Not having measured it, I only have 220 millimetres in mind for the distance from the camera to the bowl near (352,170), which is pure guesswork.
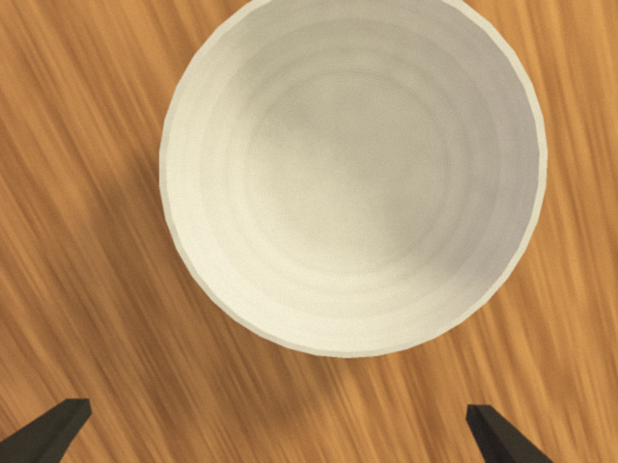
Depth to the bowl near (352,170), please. approximately 190 millimetres
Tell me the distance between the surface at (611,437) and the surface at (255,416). approximately 199 millimetres
